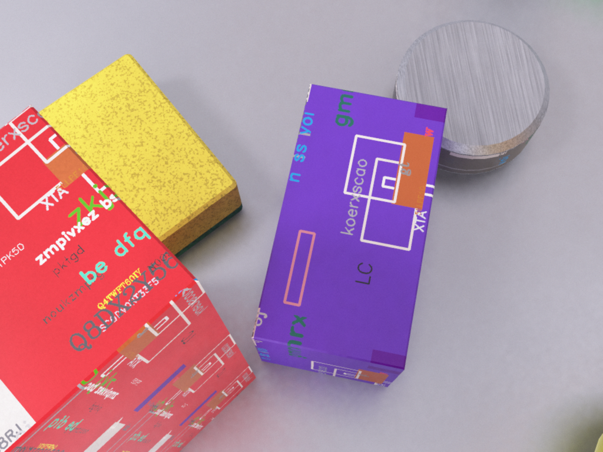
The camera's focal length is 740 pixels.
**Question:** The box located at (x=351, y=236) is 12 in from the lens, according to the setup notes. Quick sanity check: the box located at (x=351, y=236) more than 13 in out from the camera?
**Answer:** no

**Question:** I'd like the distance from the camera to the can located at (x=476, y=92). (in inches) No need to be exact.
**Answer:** 14

